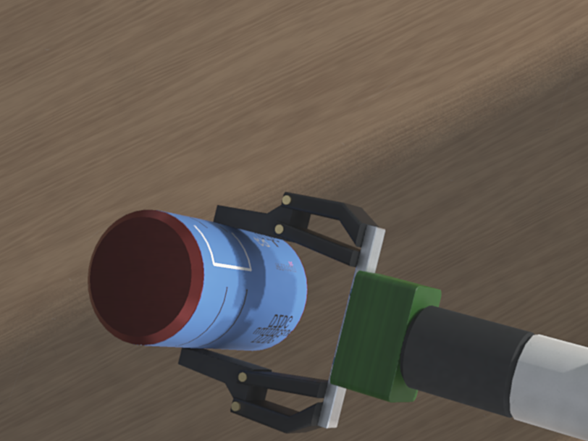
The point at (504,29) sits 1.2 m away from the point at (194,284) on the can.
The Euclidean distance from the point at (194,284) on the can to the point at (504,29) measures 1.2 m.
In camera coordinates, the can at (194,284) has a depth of 0.67 m.
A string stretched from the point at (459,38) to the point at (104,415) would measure 0.641 m.
